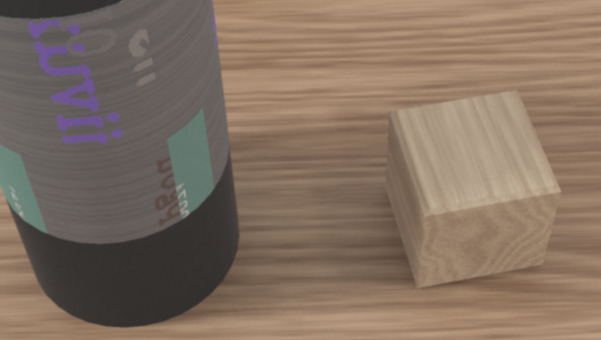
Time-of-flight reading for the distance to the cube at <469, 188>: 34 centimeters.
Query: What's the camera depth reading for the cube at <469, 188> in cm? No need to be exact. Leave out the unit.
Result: 34
